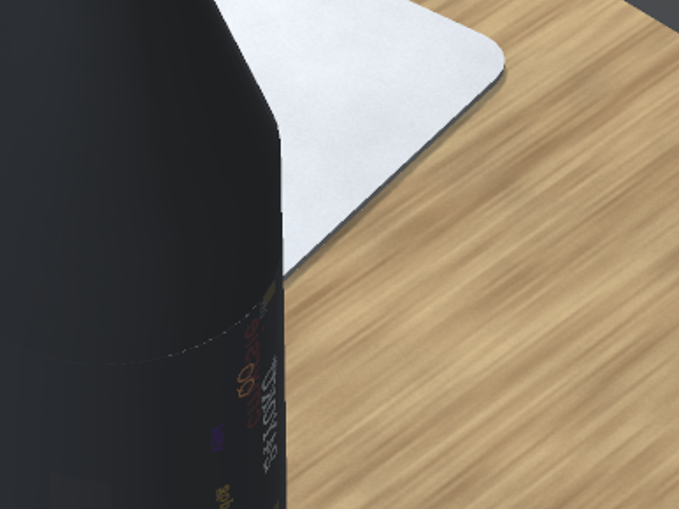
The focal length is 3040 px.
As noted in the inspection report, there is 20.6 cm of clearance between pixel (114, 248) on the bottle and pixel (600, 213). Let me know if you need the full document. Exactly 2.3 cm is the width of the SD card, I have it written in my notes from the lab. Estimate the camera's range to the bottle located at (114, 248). ~44.1 cm
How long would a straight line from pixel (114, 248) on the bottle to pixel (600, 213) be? 20.6 cm
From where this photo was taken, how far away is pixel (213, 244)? ~44.7 cm
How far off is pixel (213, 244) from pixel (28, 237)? ~2.7 cm
